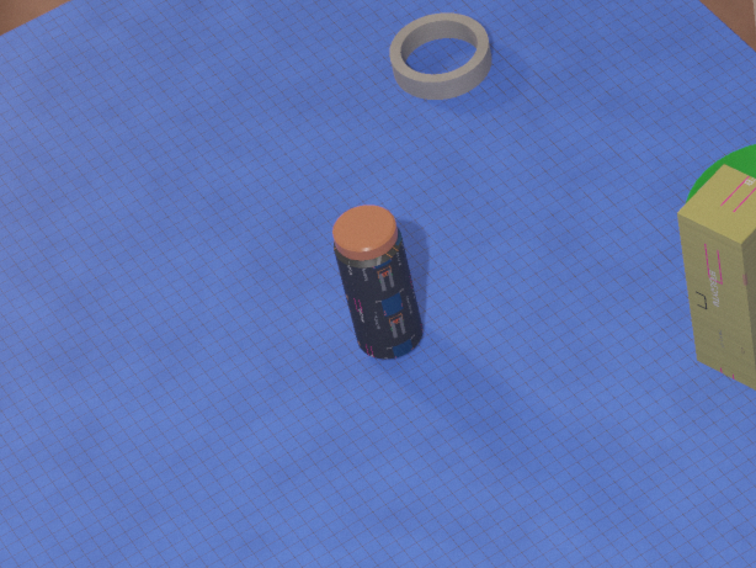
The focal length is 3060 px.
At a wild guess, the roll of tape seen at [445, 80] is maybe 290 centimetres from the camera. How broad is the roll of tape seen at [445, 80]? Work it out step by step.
Distance from the camera: about 297.5 cm
Edge pixels: (391, 66), (489, 46)
Apparent size = sqrt((489 - 391)^2 + (66 - 46)^2) = 100 px
Real size = distance from the camera * apparent size / focal length = 297.5 * 100 / 3060 = 9.7 cm
